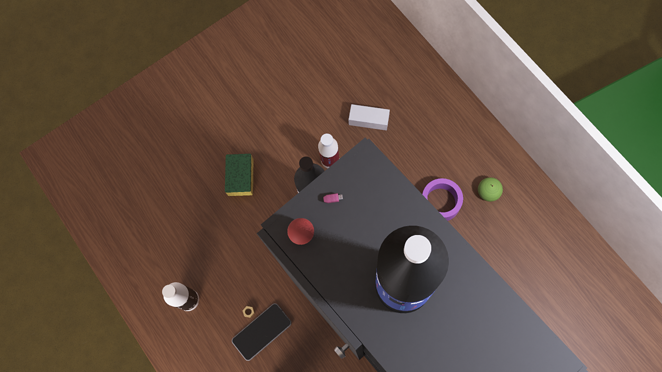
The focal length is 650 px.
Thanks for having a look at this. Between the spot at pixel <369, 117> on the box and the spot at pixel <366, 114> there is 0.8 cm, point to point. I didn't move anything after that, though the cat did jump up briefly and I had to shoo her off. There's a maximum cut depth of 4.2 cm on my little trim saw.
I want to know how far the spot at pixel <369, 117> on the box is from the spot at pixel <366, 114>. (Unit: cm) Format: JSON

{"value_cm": 0.8}

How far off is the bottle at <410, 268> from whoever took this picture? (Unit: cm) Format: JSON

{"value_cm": 60.1}

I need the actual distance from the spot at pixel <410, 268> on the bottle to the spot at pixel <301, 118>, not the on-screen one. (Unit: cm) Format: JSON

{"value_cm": 83.4}

